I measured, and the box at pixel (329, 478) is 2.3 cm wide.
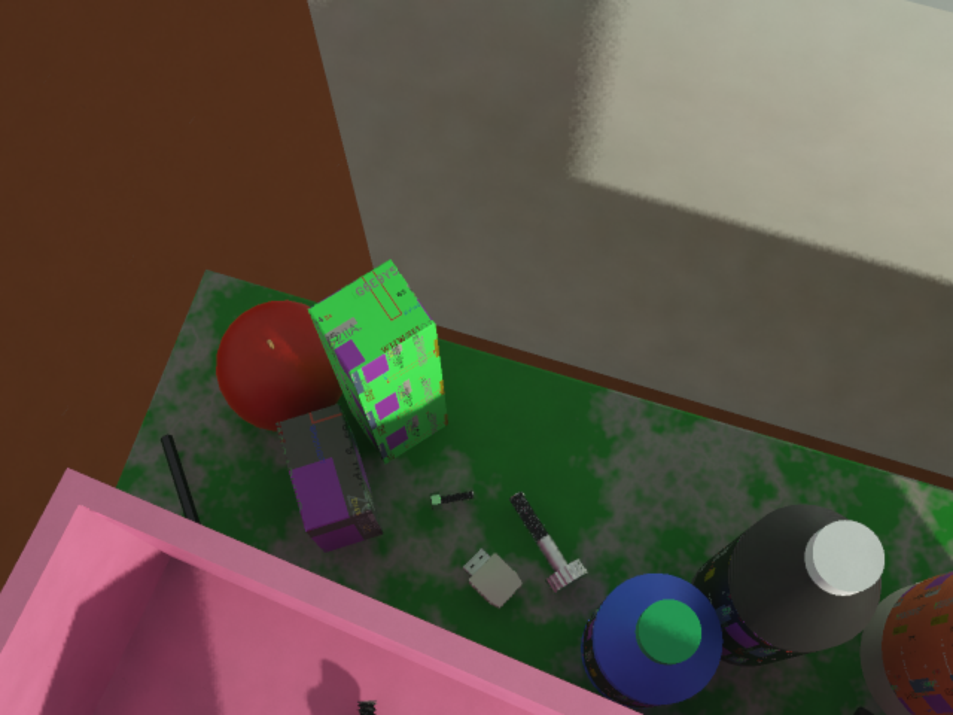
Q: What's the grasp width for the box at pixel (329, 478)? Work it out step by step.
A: Actual size ≈ 2.3 cm (given)
So the width is 2.3 cm.
